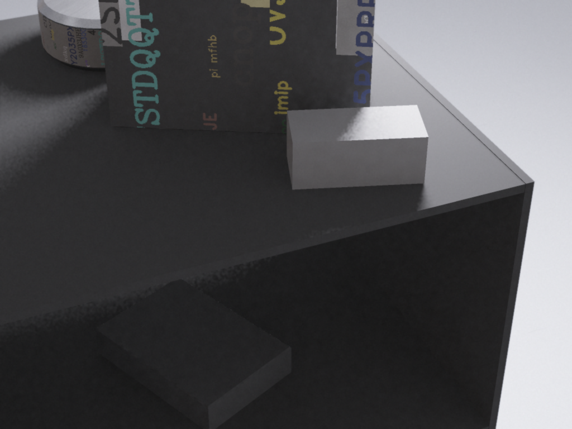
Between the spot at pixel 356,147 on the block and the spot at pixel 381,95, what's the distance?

Straight line: 10.1cm.

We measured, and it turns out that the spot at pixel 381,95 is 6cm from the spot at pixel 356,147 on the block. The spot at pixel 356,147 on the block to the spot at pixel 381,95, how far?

Straight line: 6cm.

